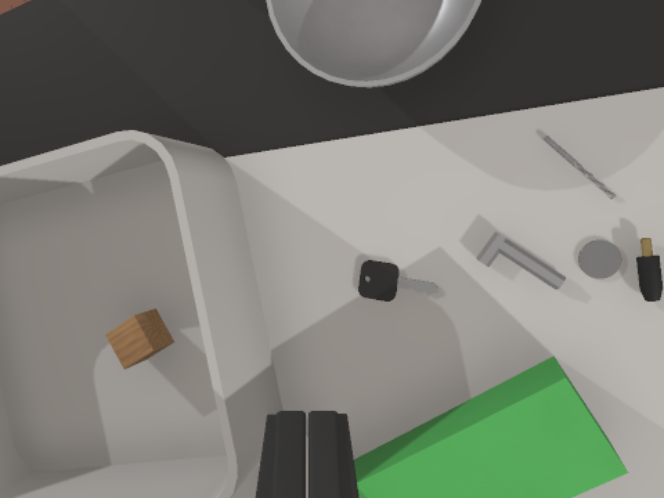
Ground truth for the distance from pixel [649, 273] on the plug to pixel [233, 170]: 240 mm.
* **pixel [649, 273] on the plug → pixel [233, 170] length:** 240 mm.
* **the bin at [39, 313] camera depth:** 389 mm.
